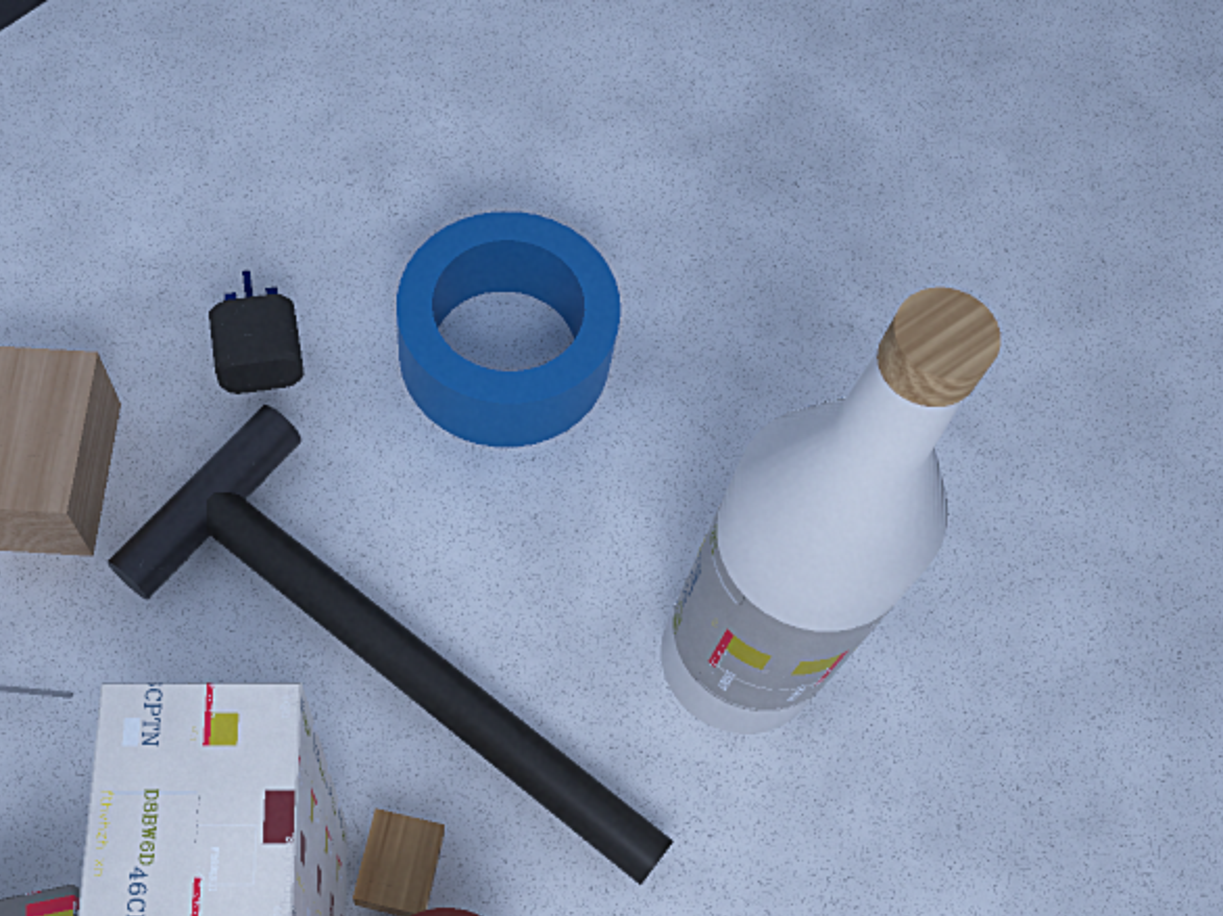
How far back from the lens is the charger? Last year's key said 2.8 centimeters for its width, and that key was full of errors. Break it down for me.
True size: about 4.2 cm
Opposite edges: (212, 336), (295, 324)
Size in pixels = sqrt((295 - 212)^2 + (336 - 324)^2) = 84 px
Focal length: about 1400 px
Distance = focal length * true size / size in pixels = 1400 * 4.2 / 84 = 70.0 cm
